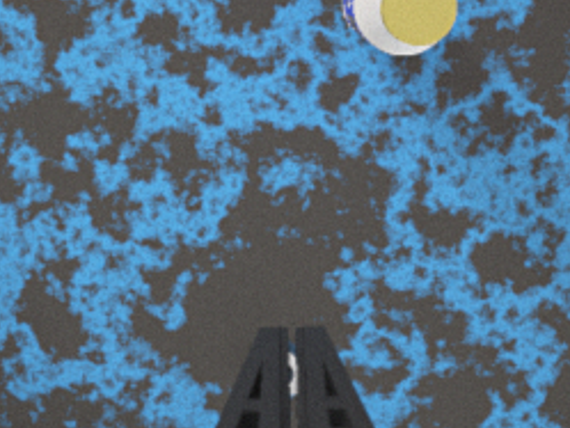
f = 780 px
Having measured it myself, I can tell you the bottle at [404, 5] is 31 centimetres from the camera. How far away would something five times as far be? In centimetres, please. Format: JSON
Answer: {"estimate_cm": 155}
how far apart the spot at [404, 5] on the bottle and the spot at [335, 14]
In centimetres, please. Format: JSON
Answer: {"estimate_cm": 14.3}
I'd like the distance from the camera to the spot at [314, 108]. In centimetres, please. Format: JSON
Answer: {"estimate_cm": 46.4}
